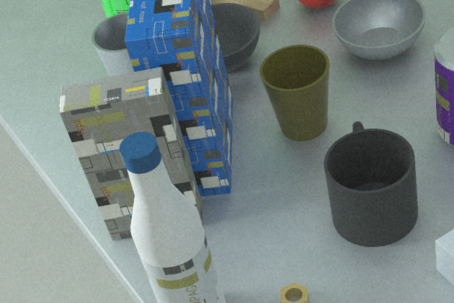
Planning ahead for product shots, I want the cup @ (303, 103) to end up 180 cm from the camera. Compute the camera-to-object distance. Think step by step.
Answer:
Real span ≈ 10.1 cm
Edge pixels: (294, 44), (294, 140)
Apparent span = 140 − 44 = 96 px
Focal length ≈ 1010 px
Depth = focal length × real span ÷ apparent span = 1010 × 10.1 ÷ 96 = 106.3 cm
